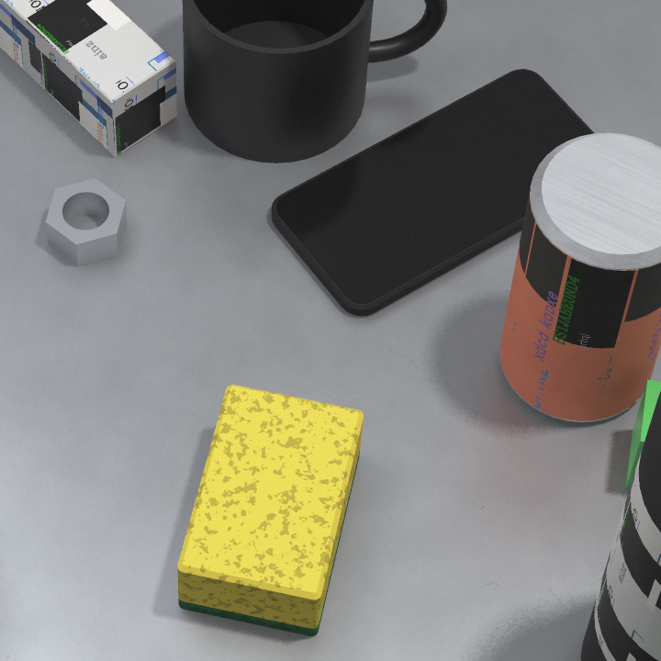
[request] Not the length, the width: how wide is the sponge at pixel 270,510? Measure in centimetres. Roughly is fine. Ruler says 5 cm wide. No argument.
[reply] 5
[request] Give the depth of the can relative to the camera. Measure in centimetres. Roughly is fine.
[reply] 75
